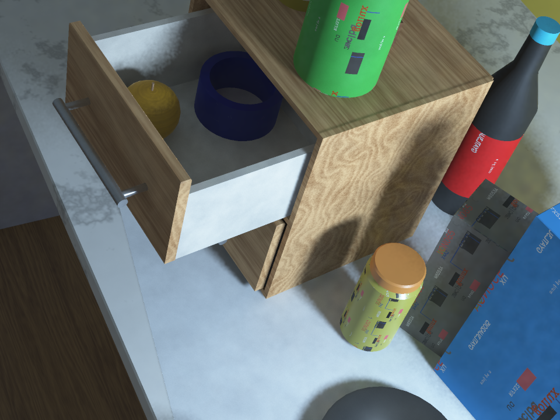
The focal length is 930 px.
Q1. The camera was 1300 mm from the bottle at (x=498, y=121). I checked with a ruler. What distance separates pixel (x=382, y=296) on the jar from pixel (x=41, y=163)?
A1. It comes to 554 mm.

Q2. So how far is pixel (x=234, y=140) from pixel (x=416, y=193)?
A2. It comes to 272 mm.

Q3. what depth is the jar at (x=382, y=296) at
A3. It's 1160 mm away.

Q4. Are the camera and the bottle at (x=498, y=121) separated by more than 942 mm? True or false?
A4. true

